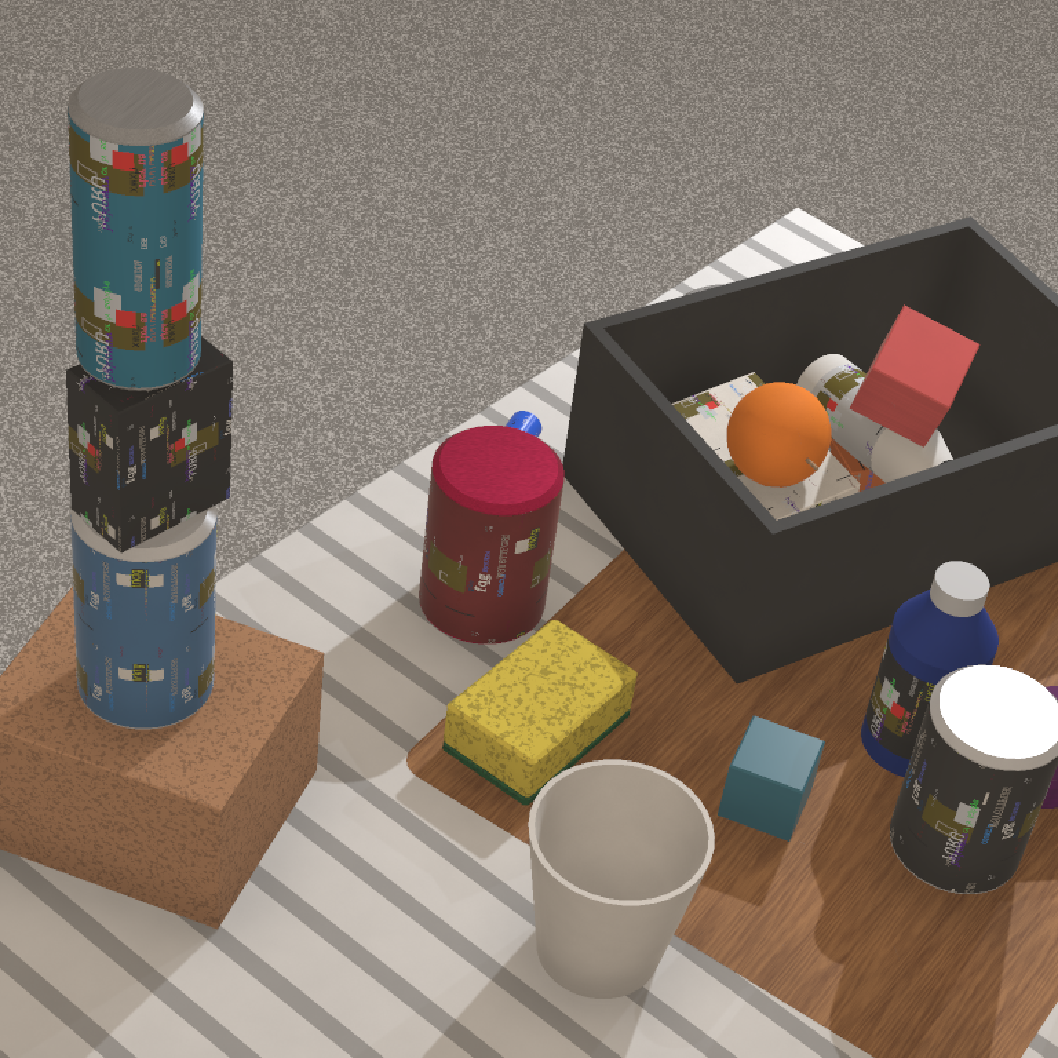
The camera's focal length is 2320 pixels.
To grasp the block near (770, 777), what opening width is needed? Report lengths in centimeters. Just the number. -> 4.5
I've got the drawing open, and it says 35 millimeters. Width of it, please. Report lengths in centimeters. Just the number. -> 3.5
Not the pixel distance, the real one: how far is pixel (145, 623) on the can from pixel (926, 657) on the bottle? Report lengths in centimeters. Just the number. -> 32.7
